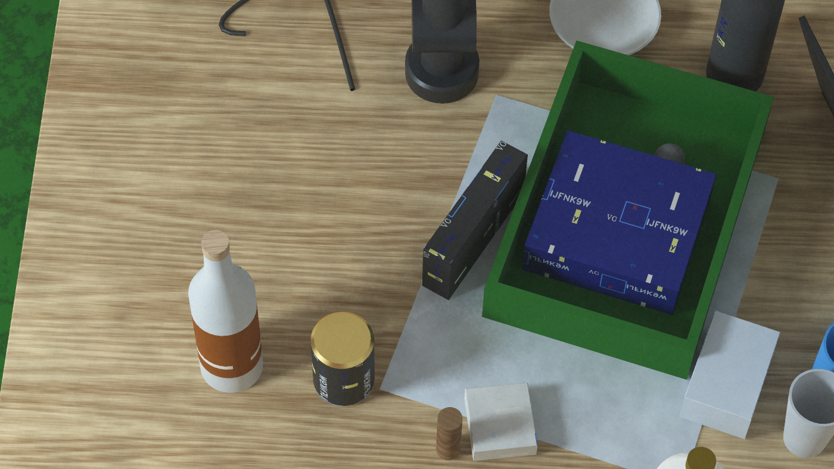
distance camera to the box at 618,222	8.9 ft
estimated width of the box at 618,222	0.6 ft
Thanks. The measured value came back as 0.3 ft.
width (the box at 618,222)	0.3 ft
